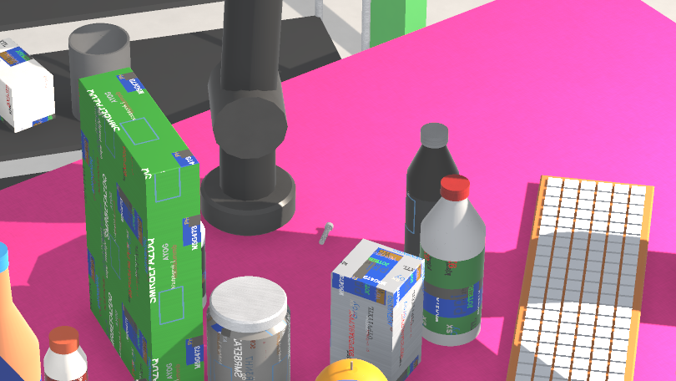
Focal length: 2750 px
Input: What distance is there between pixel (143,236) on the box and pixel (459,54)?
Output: 0.79 meters
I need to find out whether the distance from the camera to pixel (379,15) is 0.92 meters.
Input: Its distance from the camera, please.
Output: 4.56 meters
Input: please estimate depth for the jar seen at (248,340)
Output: 2.78 meters
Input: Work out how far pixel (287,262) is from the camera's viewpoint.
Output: 3.03 meters
